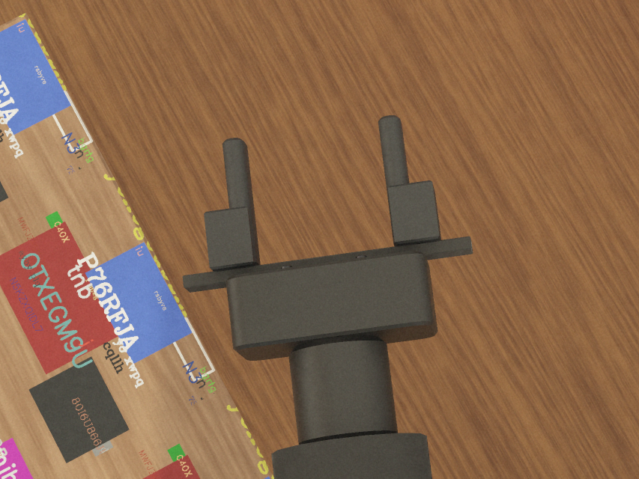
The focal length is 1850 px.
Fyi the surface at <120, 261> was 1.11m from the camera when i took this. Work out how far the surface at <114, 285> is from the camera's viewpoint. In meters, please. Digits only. 1.11
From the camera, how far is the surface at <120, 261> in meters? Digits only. 1.11
